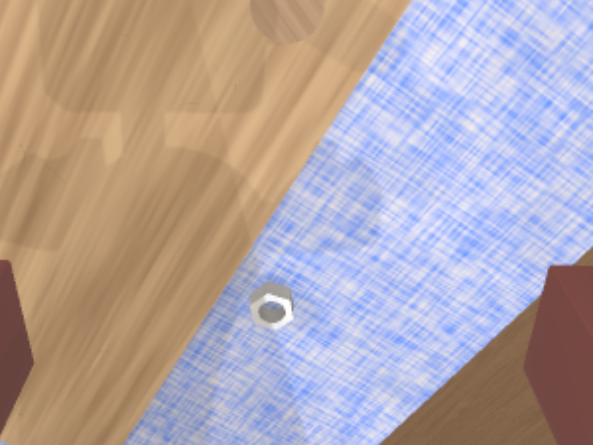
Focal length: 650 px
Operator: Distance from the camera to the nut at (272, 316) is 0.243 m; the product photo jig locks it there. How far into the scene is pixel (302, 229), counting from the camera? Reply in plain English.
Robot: 0.228 m from the camera.
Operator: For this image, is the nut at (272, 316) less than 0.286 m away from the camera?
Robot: Yes
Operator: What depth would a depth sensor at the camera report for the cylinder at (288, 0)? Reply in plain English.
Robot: 0.167 m from the camera.
